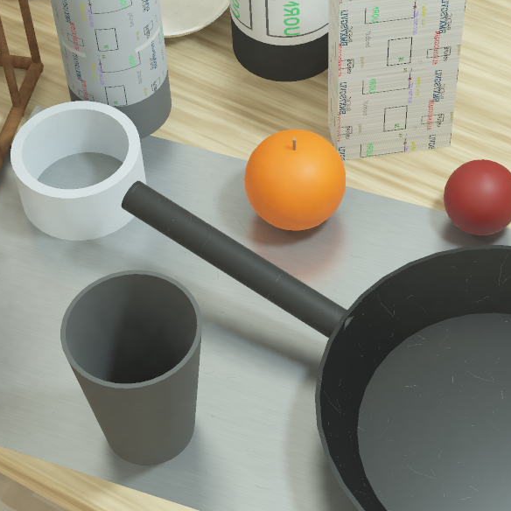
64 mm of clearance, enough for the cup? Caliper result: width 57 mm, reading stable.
yes
